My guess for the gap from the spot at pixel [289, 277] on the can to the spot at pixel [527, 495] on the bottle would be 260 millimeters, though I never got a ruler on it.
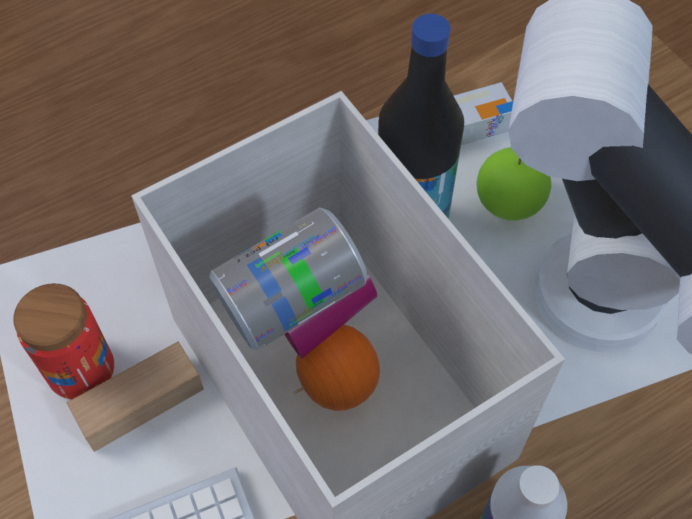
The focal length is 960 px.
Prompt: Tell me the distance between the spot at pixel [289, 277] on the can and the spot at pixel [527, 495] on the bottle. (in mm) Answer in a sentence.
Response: The spot at pixel [289, 277] on the can and the spot at pixel [527, 495] on the bottle are 244 millimeters apart.

